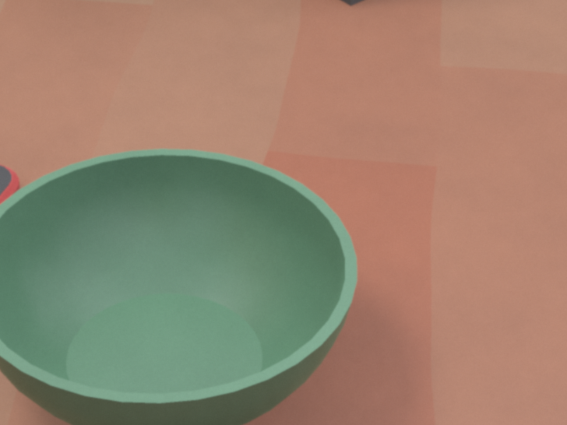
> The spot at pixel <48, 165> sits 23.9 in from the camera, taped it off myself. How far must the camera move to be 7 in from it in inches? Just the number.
16.9
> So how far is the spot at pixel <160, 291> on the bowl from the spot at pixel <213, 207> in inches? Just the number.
1.4
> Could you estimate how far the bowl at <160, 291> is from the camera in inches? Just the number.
21.2
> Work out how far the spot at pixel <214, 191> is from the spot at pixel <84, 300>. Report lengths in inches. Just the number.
2.4
